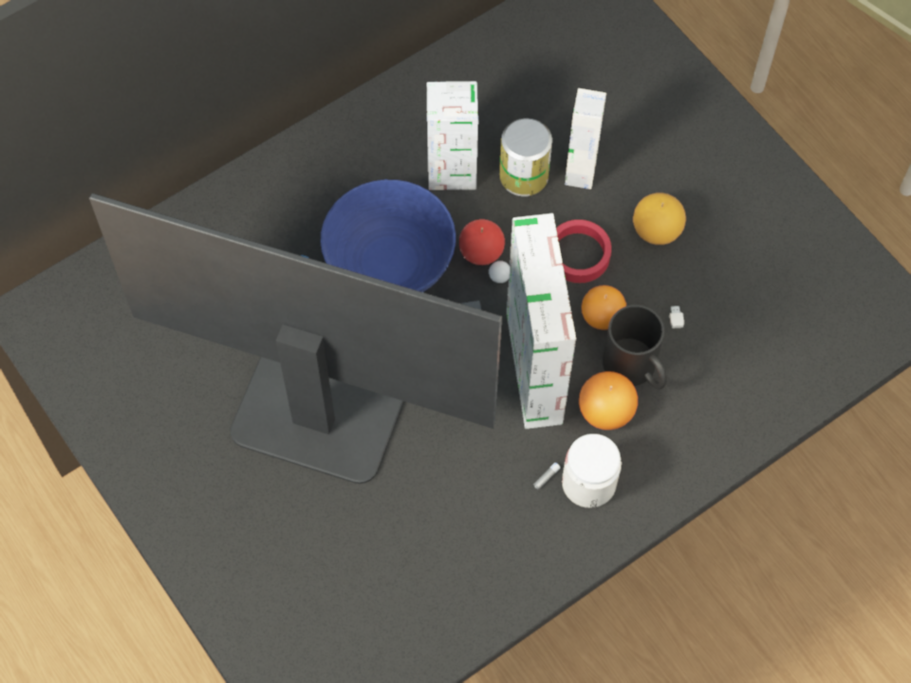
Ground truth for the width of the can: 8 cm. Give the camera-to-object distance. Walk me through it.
Actual size: about 8.0 cm (given)
Endpoints: (501, 154), (549, 159)
Size in the image = sqrt((549 - 501)^2 + (159 - 154)^2) = 48 px
Focal length: about 1710 px
Depth = focal length * actual size / size in the image = 1710 * 8.0 / 48 = 285.0 cm
